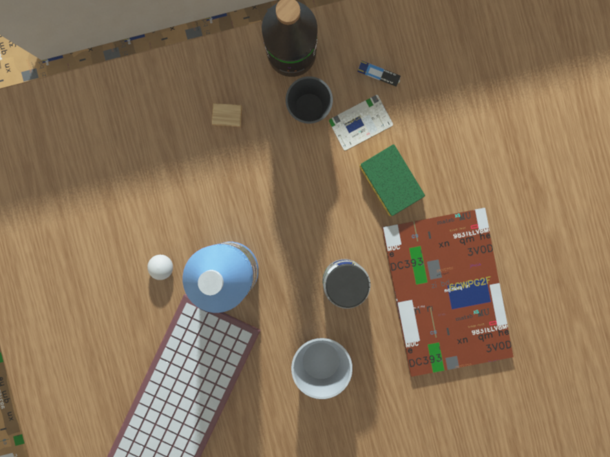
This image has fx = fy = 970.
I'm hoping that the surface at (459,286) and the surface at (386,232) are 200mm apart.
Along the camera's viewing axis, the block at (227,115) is 1476mm out.
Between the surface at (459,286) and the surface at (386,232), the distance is 139mm.
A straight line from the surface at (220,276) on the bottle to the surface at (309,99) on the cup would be 414mm long.
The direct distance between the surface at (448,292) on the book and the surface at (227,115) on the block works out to 433mm.
